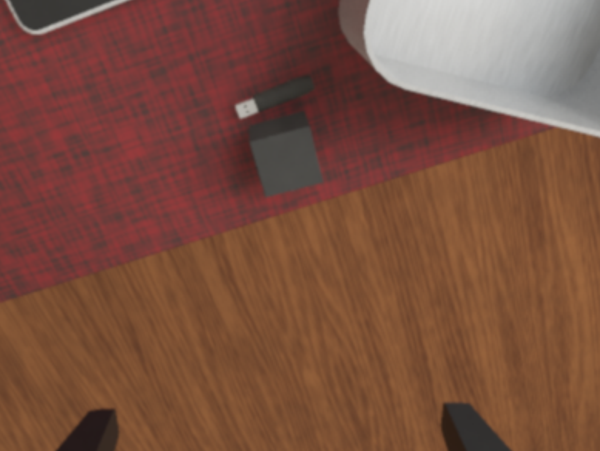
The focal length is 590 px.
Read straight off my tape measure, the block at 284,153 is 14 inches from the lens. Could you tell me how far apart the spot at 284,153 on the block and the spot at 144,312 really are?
It comes to 37.6 inches.
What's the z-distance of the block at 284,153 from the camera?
14 inches from the camera.
